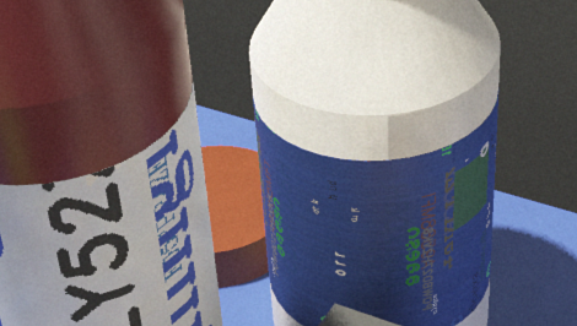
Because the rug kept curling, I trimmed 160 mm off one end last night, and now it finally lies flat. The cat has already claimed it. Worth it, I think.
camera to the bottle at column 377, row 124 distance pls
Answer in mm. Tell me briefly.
279 mm, roughly.
